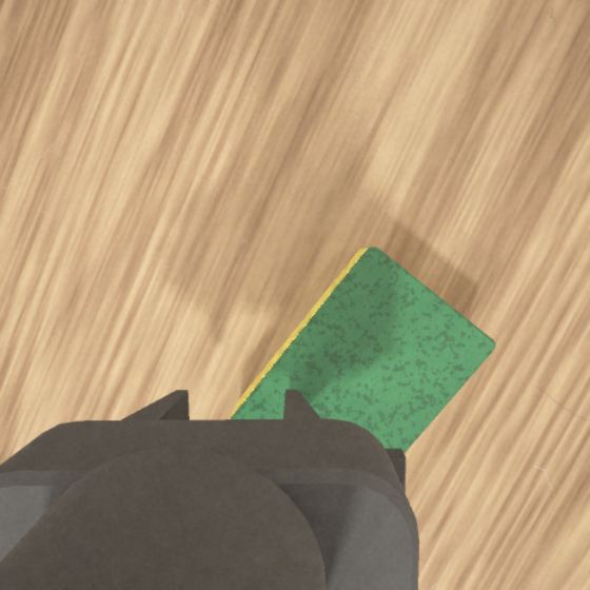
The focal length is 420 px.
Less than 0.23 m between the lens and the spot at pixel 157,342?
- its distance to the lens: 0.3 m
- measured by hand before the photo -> no
